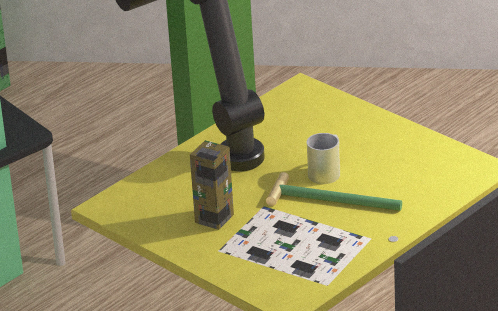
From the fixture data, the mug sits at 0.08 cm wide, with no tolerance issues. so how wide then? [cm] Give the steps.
0.08 cm can't be right, so I'll go by the picture.
Distance from the camera ≈ 531.7 cm
Endpoints: (307, 159), (339, 158)
Span in pixels = sqrt((339 - 307)^2 + (159 - 158)^2) = 32 px
Focal length ≈ 2180 px
Actual span = distance from the camera * span in pixels / focal length = 531.7 * 32 / 2180 = 7.8 cm
